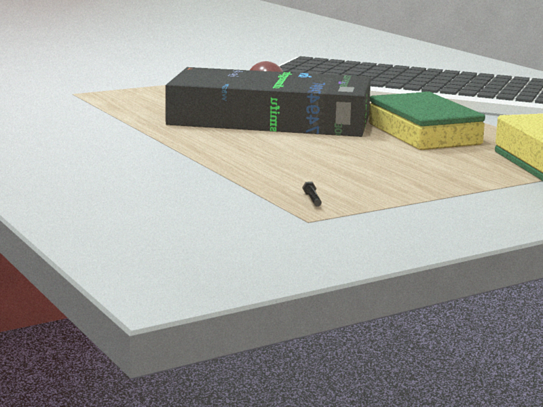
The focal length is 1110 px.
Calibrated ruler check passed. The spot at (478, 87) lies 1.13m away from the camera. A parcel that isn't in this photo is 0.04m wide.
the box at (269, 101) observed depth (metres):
1
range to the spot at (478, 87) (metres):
1.13
